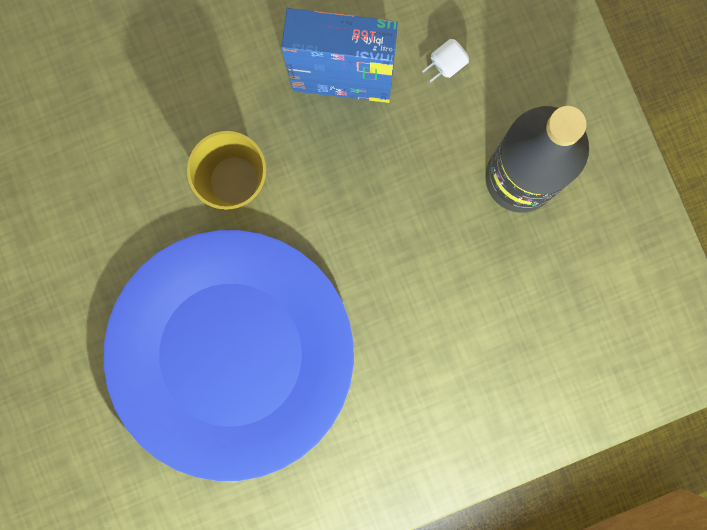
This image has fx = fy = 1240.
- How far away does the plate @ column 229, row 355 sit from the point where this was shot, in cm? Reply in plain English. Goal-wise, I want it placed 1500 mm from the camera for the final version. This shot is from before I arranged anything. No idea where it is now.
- It's about 129.5 centimeters away.
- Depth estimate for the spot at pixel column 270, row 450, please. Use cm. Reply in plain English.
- Looks like 127.7 centimeters.
